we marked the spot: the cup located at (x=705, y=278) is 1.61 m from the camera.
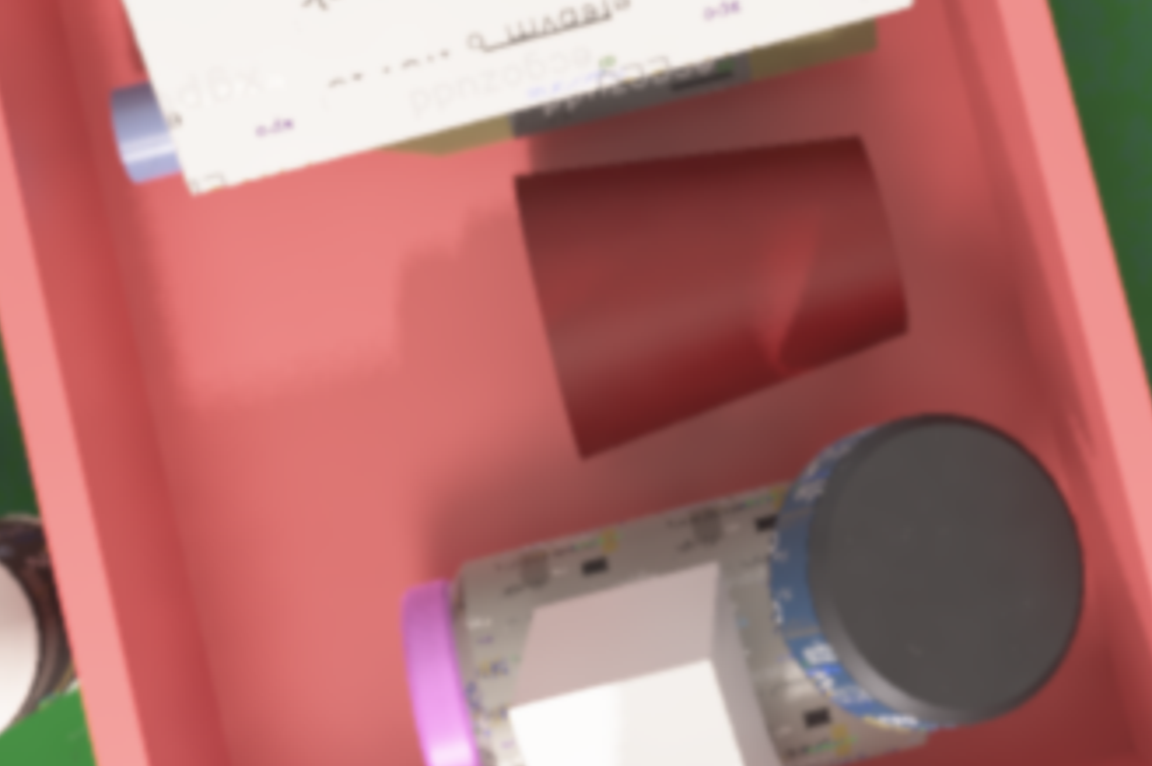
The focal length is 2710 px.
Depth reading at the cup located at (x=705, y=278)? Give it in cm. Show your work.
Depth ~ 161.0 cm, as given
Answer: 161.0 cm
